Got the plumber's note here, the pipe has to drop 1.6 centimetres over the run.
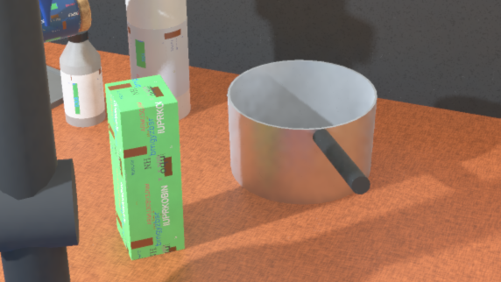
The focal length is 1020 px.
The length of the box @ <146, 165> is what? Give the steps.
Distance ≈ 123.0 cm
Opposite edges: (139, 78), (155, 255)
Apparent size = √((155 - 139)² + (255 - 78)²) = 178 px
Real size = distance × apparent size / focal length = 123.0 × 178 / 1020 = 21.5 cm
